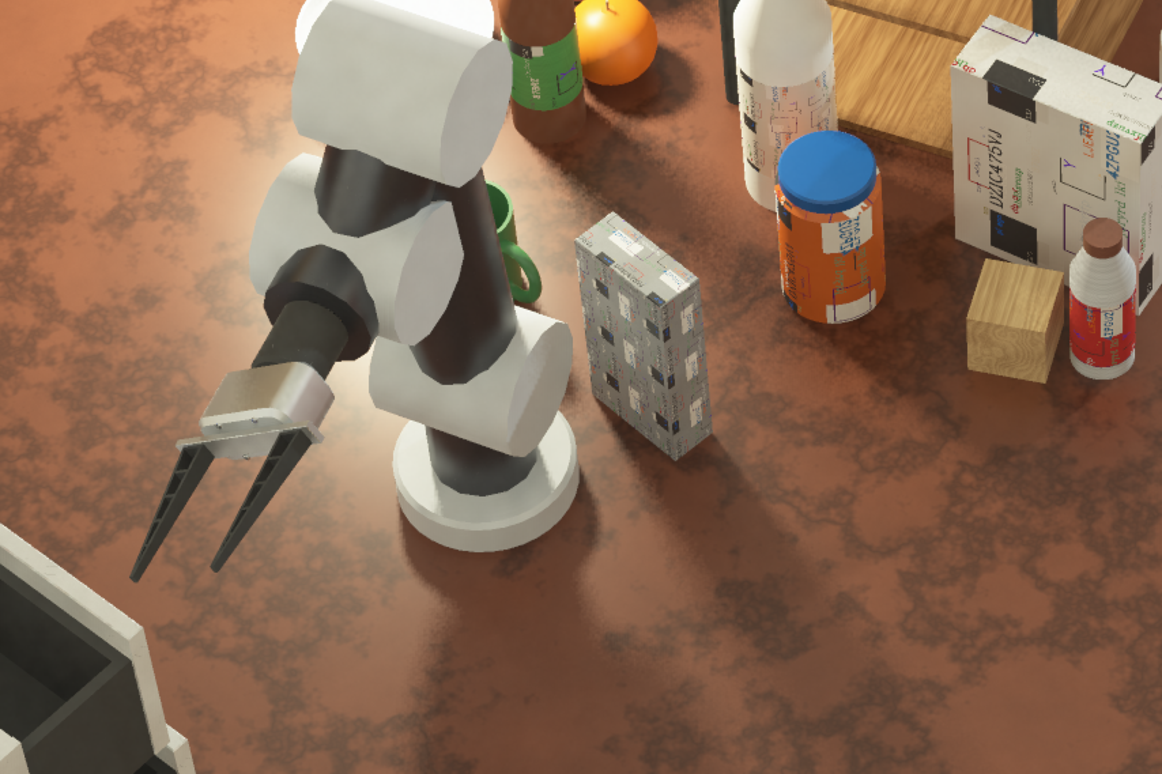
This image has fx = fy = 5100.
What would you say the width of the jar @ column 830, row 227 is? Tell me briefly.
It's about 0.08 meters across.

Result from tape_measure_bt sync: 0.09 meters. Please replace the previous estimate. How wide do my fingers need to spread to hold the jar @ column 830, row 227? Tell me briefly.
0.09 meters wide.

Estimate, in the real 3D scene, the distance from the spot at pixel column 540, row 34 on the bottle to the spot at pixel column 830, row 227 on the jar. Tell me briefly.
0.34 meters

